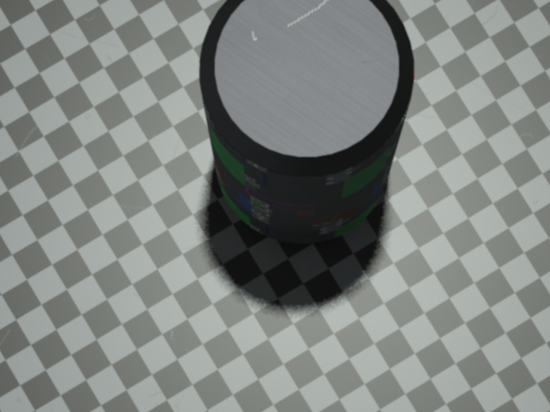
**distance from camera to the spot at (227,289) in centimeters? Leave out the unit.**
65.5

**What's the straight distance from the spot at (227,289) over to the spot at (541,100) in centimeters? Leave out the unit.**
11.2

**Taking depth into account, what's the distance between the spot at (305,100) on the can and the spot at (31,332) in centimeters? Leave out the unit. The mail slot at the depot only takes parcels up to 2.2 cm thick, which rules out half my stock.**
16.3

